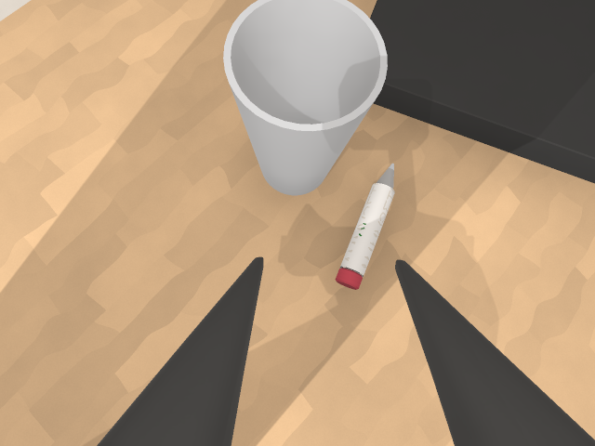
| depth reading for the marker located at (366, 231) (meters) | 0.24 |
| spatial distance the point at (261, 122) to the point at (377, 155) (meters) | 0.139 |
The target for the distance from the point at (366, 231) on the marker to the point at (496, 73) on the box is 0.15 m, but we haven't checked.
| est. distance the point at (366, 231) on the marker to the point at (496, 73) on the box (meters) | 0.146 |
